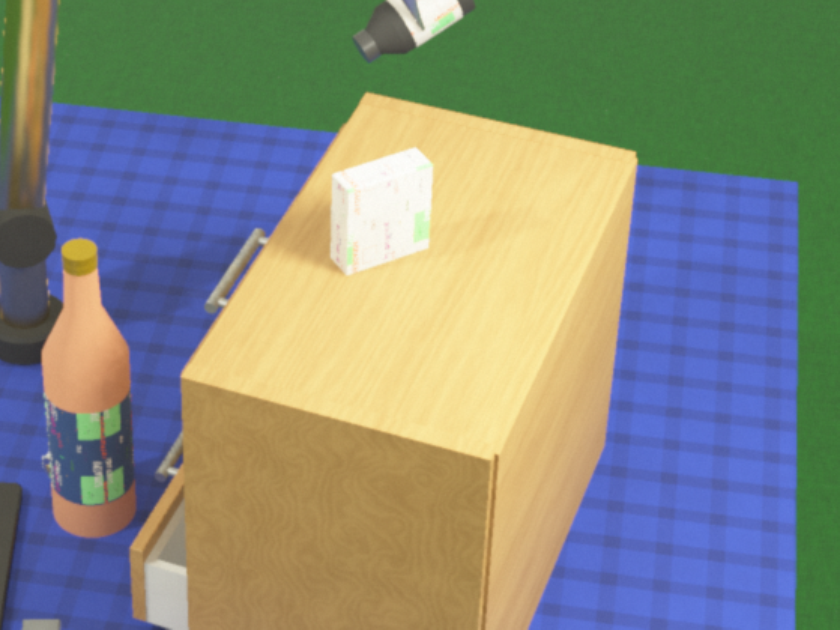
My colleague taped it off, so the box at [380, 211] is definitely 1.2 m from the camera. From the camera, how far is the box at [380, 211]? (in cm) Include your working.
Depth = 120.0 cm (as stated)
No estimate is needed, so the answer is 120.0 cm.
